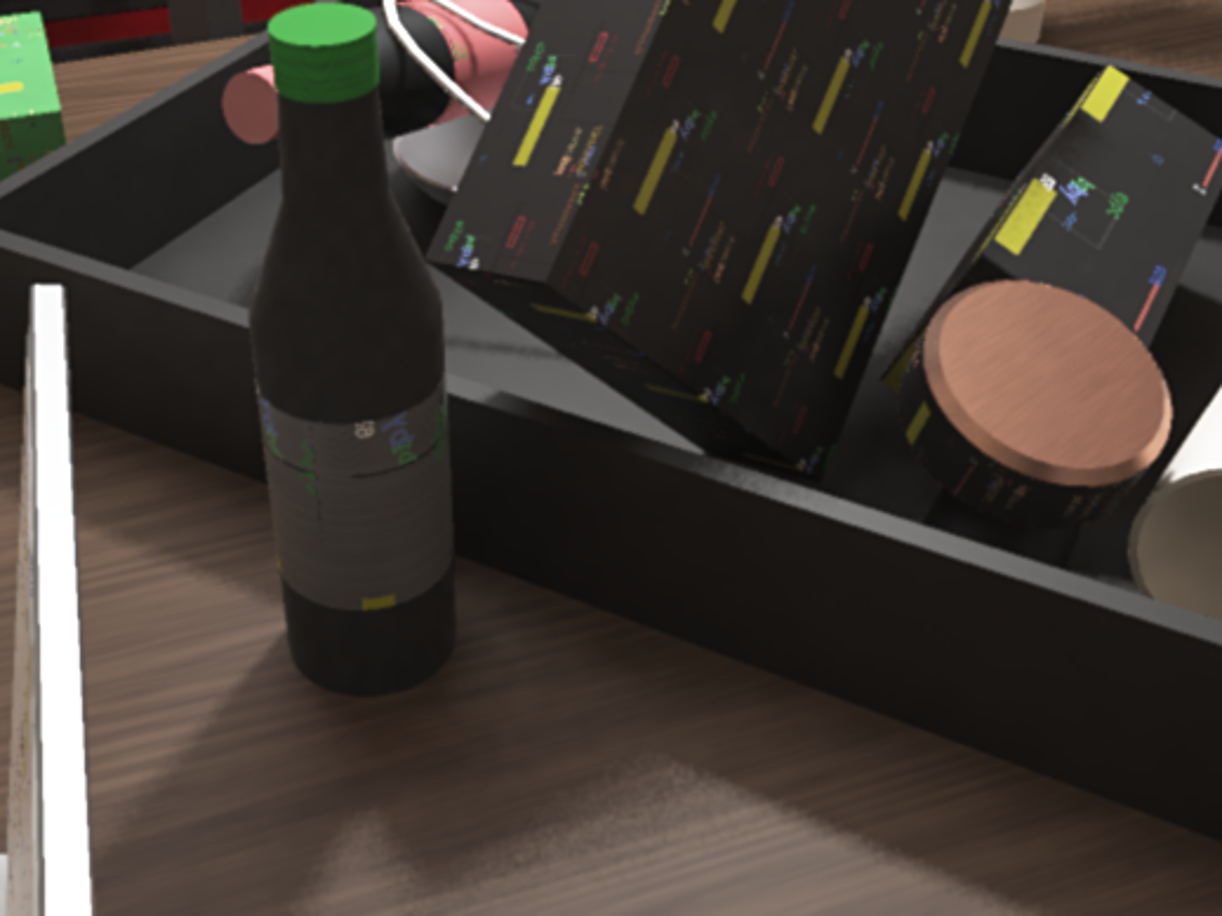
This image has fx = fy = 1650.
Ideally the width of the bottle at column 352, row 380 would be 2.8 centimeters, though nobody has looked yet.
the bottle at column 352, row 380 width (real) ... 5.8 centimeters
